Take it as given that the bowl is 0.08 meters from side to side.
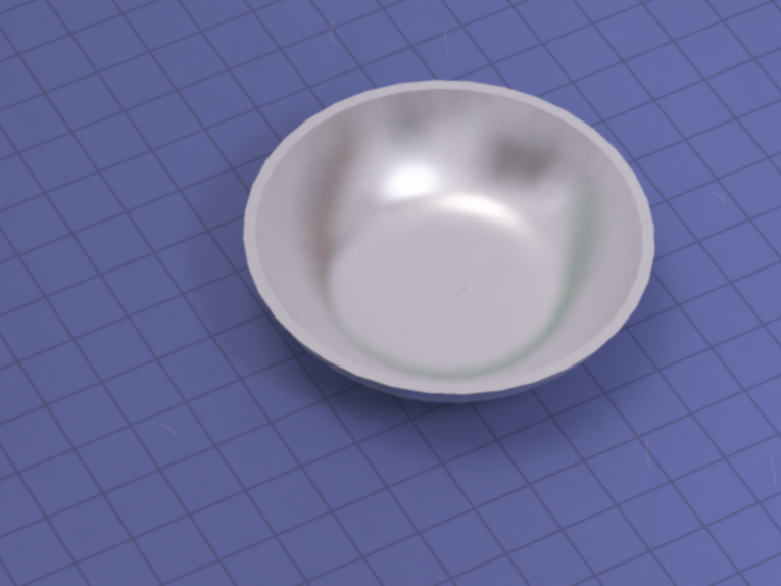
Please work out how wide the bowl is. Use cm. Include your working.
Actual size = 8.0 cm (given)
So the width is 8.0 cm.
